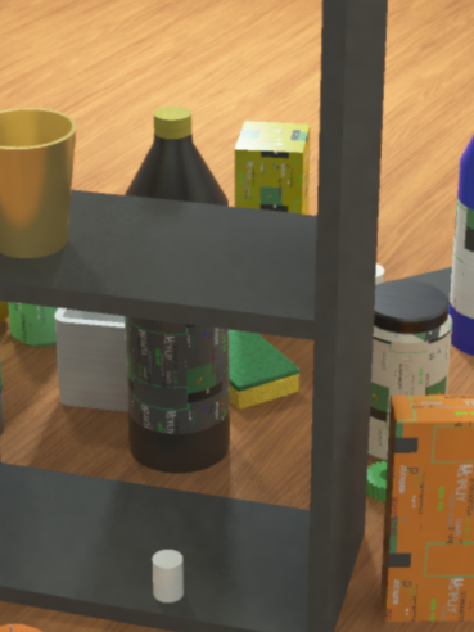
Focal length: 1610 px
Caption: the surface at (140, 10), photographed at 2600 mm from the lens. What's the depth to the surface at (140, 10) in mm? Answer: 2600 mm.
